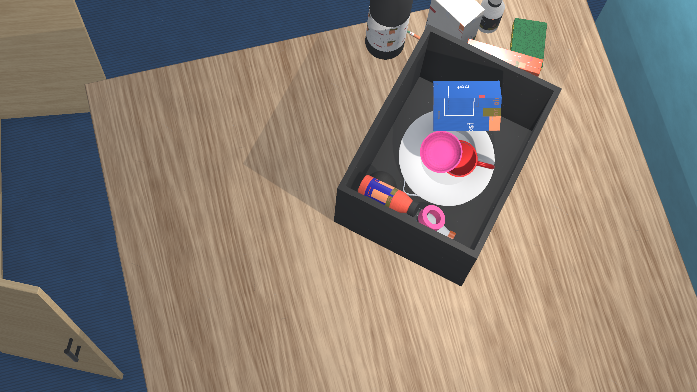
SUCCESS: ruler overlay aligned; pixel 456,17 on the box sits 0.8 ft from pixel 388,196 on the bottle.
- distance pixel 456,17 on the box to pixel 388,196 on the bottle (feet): 0.8
